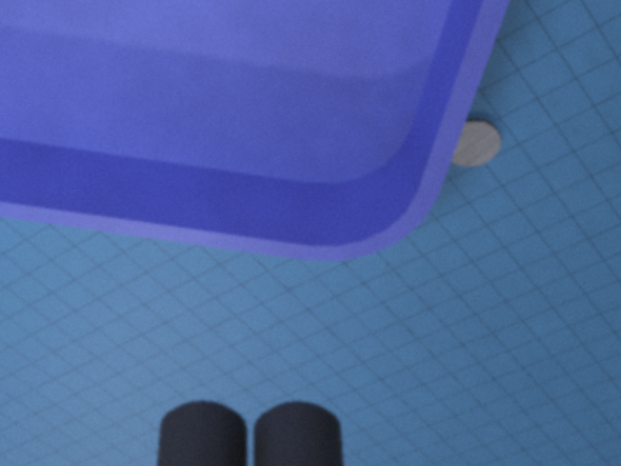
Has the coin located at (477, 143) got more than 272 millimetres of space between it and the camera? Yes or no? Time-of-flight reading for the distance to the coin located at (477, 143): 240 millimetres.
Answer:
no
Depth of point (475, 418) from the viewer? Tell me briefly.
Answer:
That's 319 millimetres.
